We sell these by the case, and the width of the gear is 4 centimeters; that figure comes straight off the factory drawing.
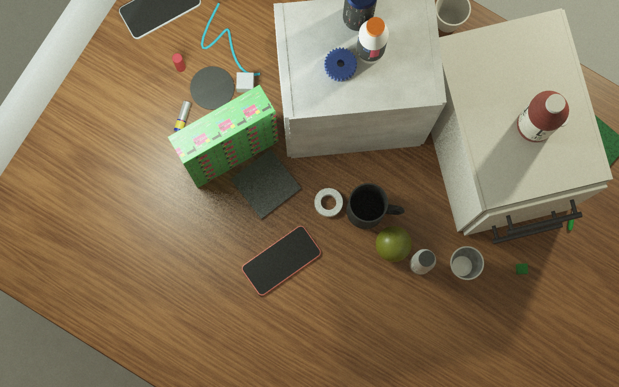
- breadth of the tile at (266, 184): 7 centimeters.
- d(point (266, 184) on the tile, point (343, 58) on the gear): 33 centimeters.
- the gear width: 4 centimeters.
